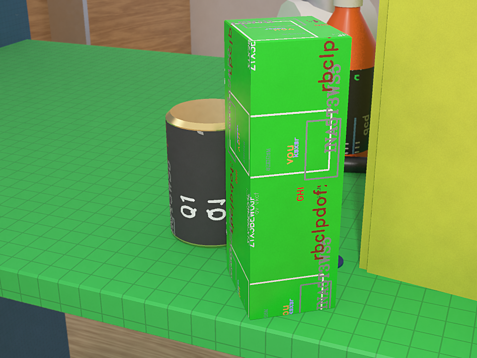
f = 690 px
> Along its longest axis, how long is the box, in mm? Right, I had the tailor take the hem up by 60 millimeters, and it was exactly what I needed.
206 millimeters.
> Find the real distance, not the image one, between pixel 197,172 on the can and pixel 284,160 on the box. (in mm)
124 millimeters.
